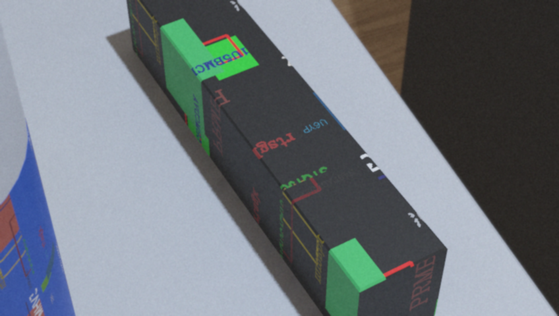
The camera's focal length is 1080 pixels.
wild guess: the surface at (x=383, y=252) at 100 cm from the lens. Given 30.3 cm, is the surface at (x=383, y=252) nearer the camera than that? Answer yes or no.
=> No
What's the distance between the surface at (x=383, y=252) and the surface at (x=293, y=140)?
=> approx 6.2 cm
